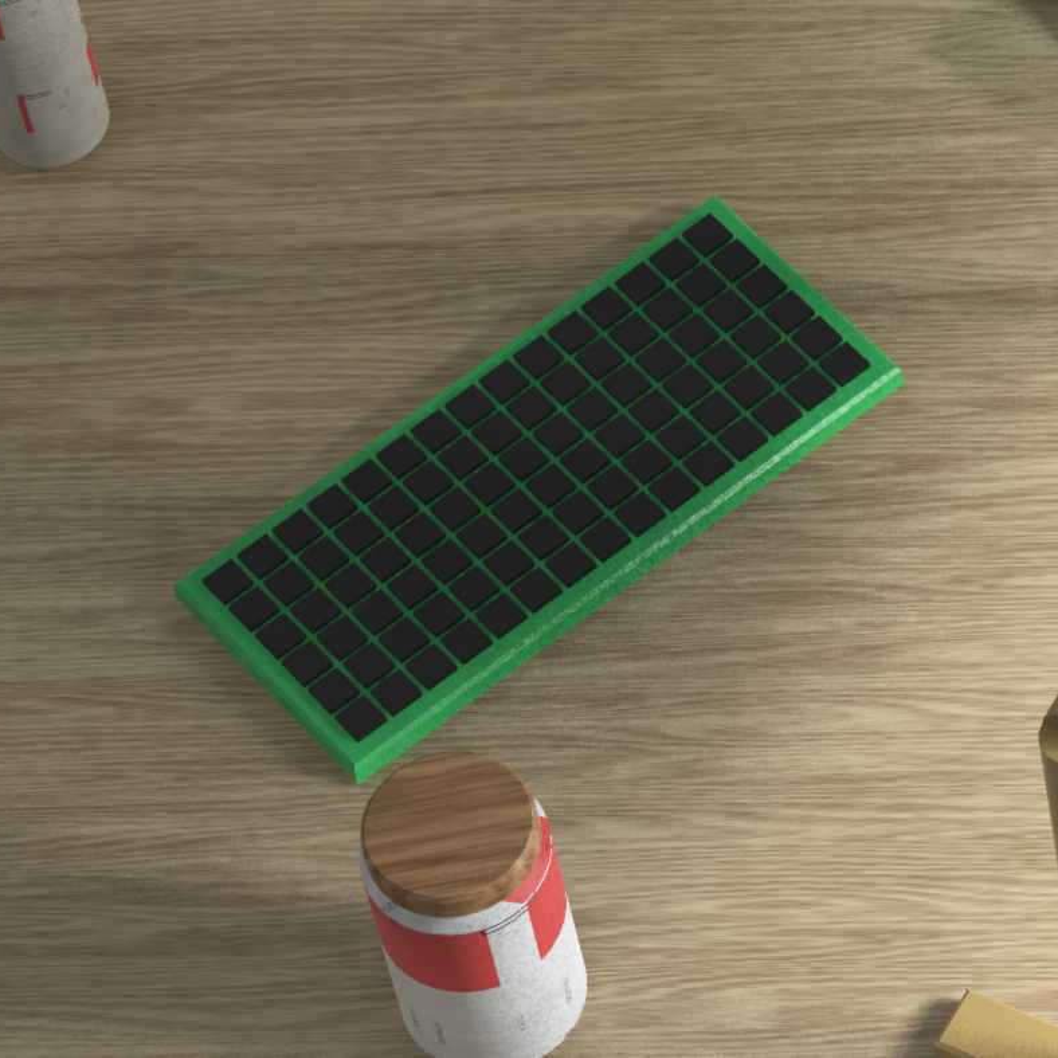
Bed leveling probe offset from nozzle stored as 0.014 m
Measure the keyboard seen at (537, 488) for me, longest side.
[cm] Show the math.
Depth ~ 342.1 cm
Edges: (264, 686), (809, 285)
Size in the image = sqrt((809 - 264)**2 + (686 - 285)**2) = 677 px
Focal length ~ 7940 px
Physical size = depth * size in the image / focal length = 342.1 * 677 / 7940 = 29.2 cm
